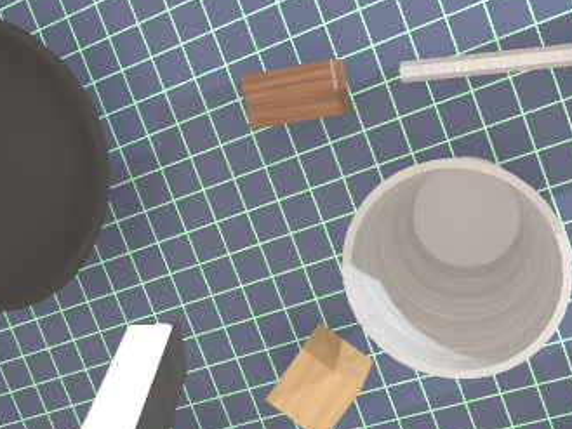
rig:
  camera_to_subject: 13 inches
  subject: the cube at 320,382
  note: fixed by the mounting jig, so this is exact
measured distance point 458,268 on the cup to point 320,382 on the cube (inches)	3.3
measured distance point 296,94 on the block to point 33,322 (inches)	8.4
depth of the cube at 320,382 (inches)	13
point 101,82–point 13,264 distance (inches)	4.3
